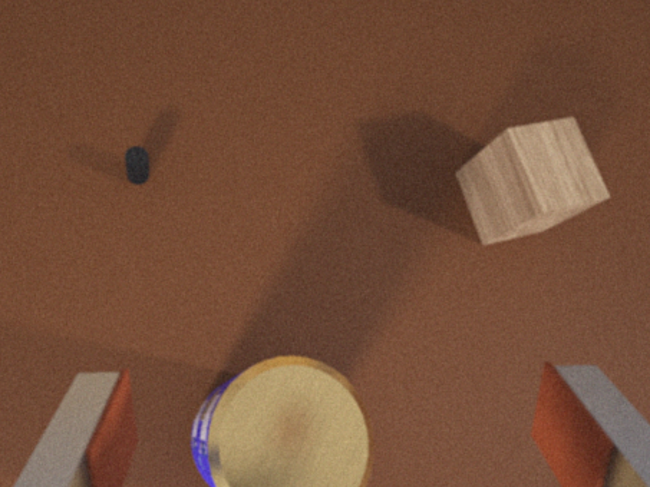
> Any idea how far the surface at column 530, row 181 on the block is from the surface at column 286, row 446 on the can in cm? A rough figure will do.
23
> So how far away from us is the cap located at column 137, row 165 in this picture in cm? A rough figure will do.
33
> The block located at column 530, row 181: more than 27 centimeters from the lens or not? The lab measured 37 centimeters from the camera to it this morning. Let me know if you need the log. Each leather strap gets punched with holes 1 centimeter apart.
Yes
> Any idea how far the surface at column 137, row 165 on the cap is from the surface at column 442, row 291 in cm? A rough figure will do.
23
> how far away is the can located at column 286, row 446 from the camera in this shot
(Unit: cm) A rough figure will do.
22
